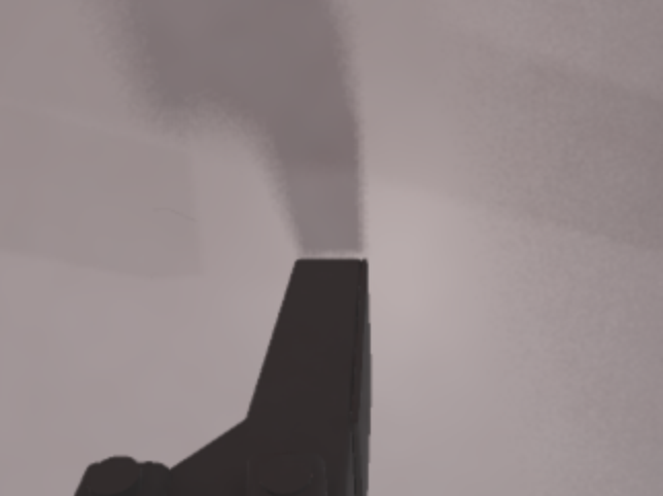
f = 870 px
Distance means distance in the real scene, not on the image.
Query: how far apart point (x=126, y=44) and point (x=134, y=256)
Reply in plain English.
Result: I get 3.3 centimetres.
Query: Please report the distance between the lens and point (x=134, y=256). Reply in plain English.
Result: The depth is 13.3 centimetres.
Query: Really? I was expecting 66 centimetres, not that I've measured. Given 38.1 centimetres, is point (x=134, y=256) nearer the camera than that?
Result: Yes
